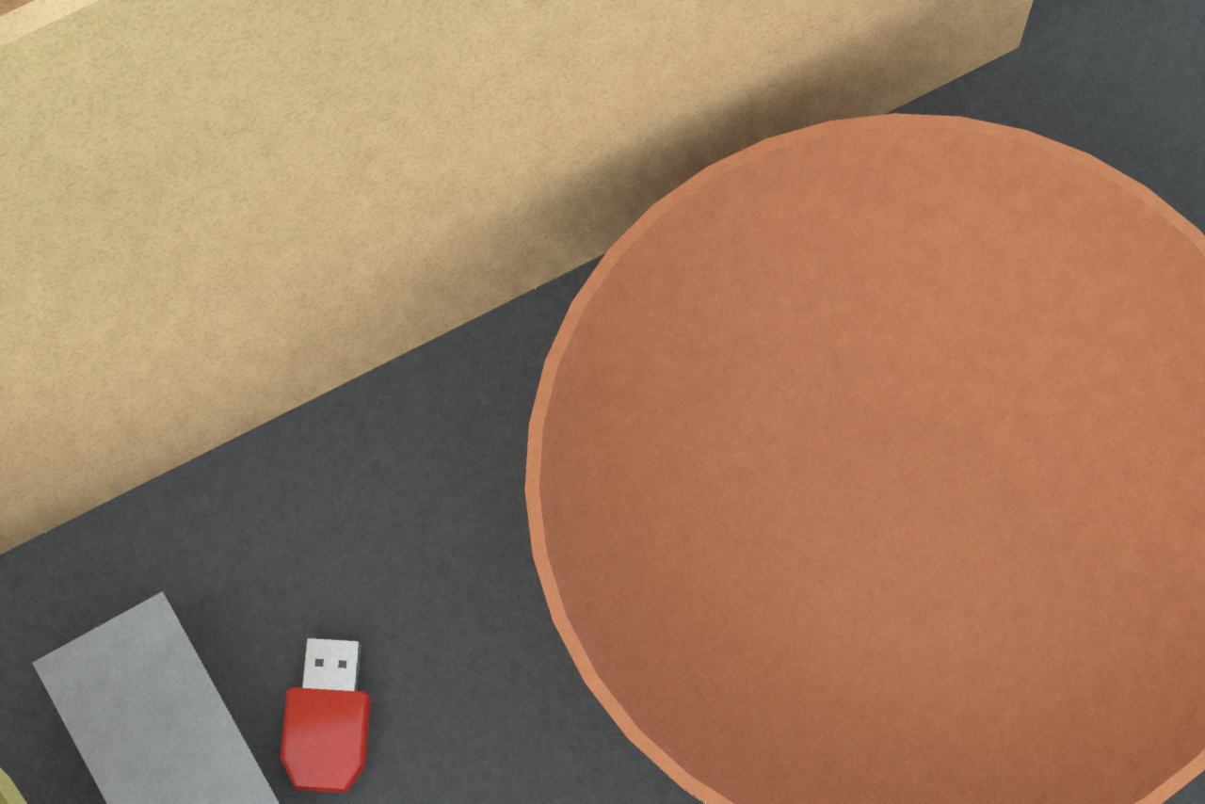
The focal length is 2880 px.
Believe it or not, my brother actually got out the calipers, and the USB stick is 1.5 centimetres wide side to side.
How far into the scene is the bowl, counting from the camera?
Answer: The depth of the bowl is 53.1 centimetres.
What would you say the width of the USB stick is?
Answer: The USB stick measures 1.5 centimetres across.
